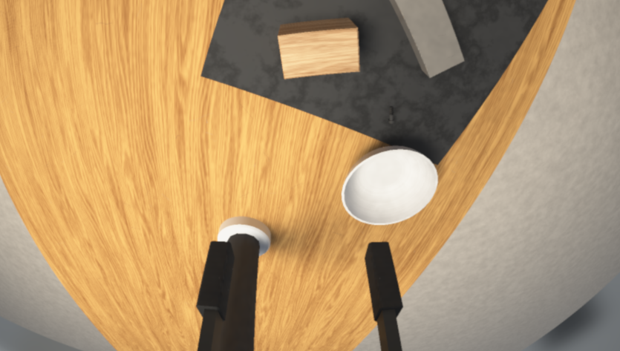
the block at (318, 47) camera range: 10.6 inches
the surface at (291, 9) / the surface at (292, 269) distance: 18.4 inches
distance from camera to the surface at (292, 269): 23.2 inches
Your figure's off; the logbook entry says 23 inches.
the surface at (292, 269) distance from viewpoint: 23 inches
